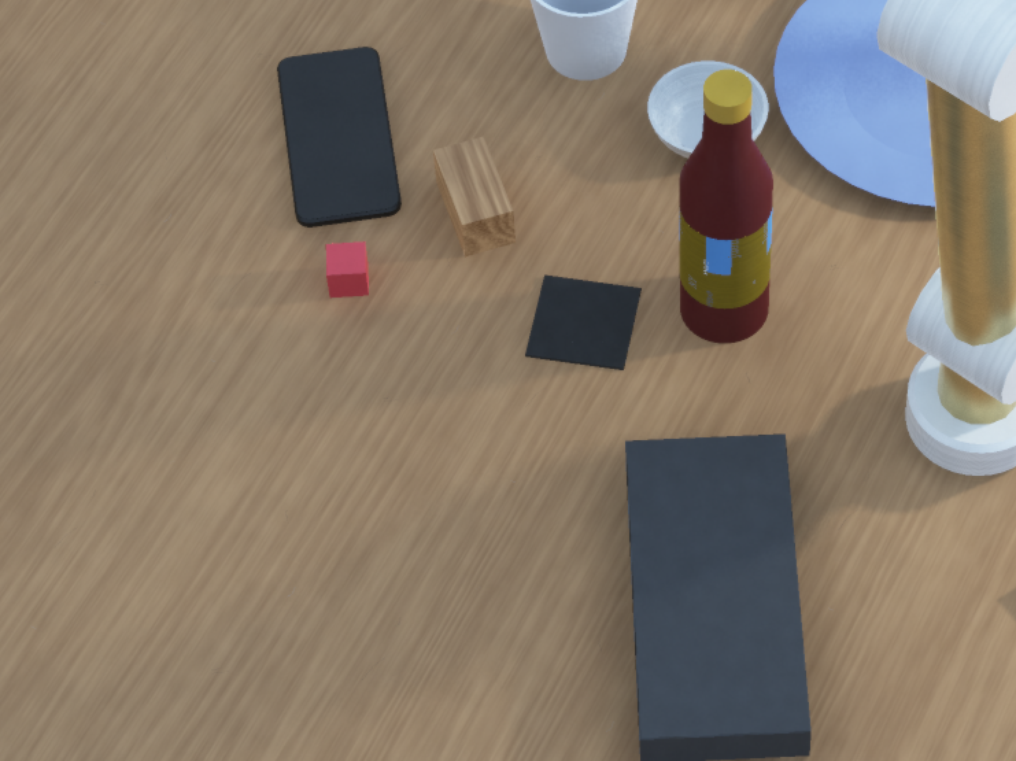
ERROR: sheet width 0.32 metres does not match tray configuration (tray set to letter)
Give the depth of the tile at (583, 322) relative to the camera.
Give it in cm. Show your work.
Real size ≈ 6.7 cm
Endpoints: (535, 315), (632, 329)
Apparent size = √((632 − 535)² + (329 − 315)²) = 98 px
Focal length ≈ 3090 px
Distance = focal length × real size ÷ apparent size = 3090 × 6.7 ÷ 98 = 211.3 cm
